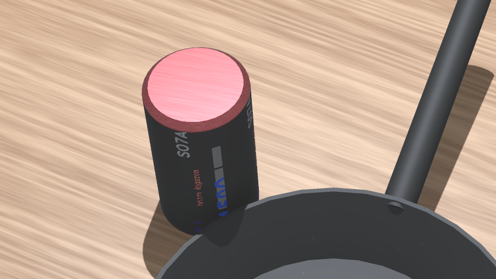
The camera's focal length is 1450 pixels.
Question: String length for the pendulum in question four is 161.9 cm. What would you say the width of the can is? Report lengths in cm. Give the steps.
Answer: Distance ~ 89.8 cm
Edge pixels: (151, 148), (253, 131)
Size in pixels = sqrt((253 - 151)**2 + (148 - 131)**2) = 103 px
True size = distance * size in pixels / focal length = 89.8 * 103 / 1450 = 6.4 cm
